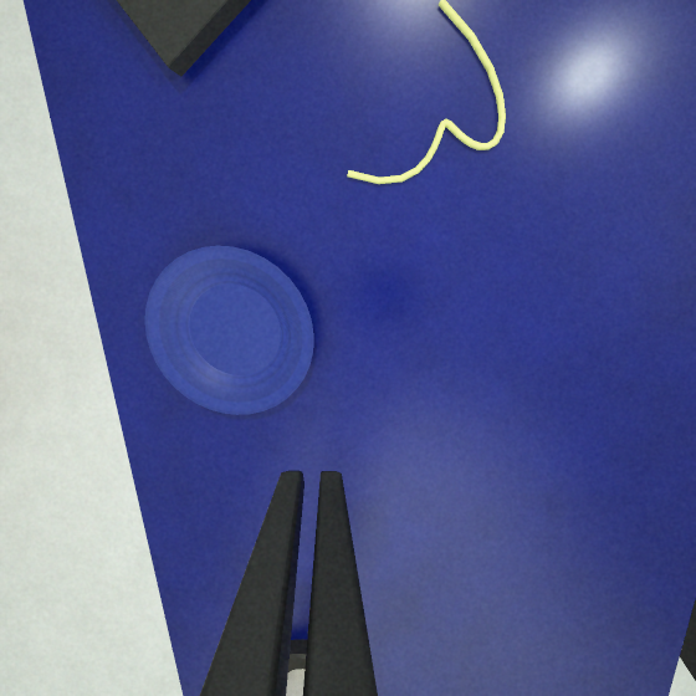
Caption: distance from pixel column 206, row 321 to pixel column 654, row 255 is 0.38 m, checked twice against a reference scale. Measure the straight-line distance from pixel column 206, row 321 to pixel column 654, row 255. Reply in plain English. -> In the real scene, pixel column 206, row 321 and pixel column 654, row 255 are separated by 0.38 m, point to point.
